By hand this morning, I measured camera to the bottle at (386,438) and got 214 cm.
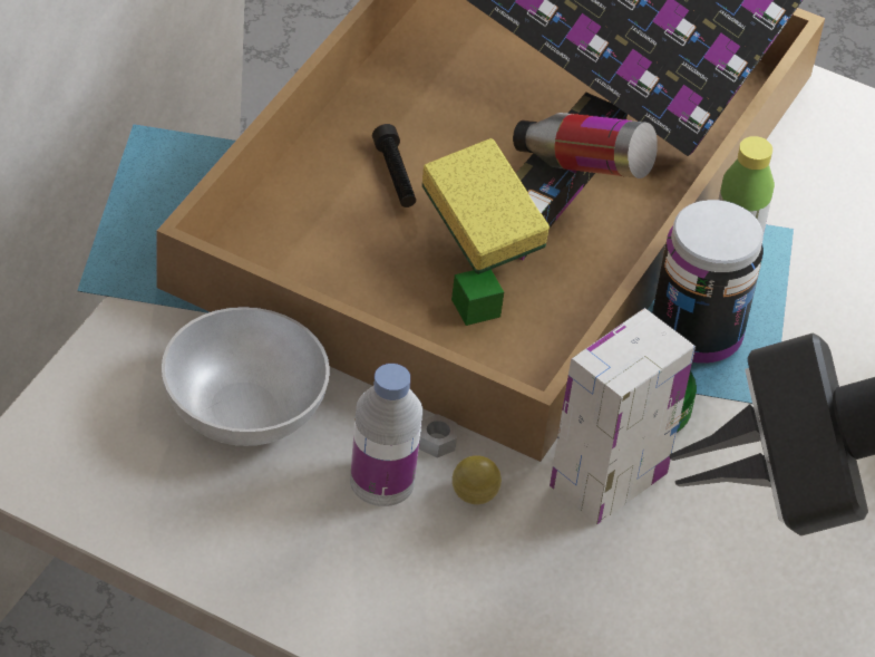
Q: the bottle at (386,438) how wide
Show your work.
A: Depth = 214.0 cm (given)
Opposite edges: (354, 431), (419, 438)
Span in pixels = sqrt((419 - 354)^2 + (438 - 431)^2) = 65 px
Focal length: about 2840 px
Actual span = depth * span in pixels / focal length = 214.0 * 65 / 2840 = 4.9 cm
